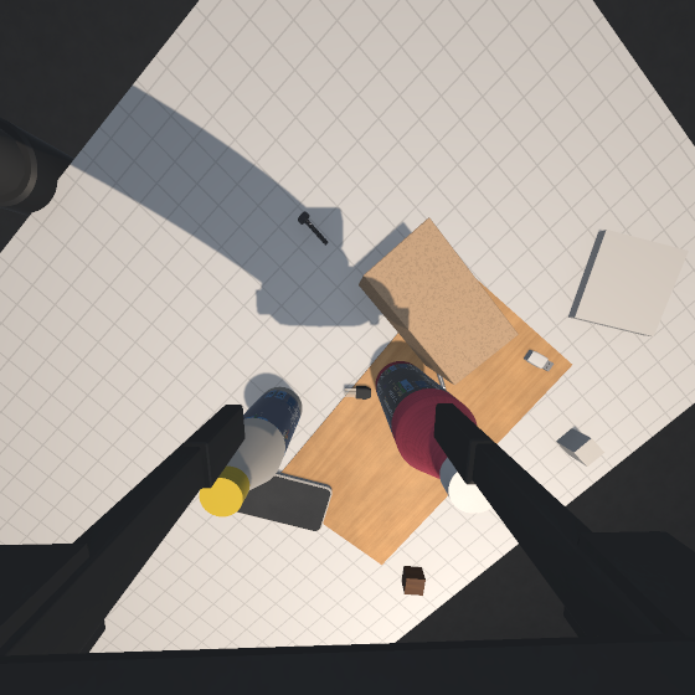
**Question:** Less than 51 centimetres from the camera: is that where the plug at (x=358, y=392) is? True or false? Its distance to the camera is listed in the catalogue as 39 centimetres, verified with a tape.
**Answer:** True.

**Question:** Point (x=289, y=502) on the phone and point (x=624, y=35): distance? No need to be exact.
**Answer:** I get 234 centimetres.

